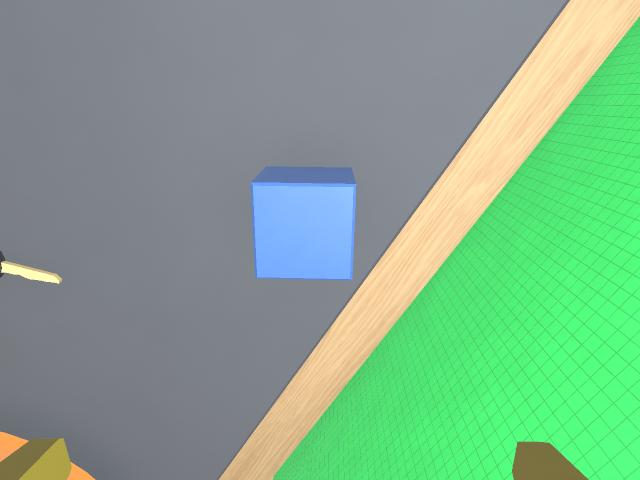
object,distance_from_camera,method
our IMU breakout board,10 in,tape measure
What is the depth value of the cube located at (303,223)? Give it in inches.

It's 6.2 in away.

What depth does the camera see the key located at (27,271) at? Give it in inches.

Approximately 8.3 in.

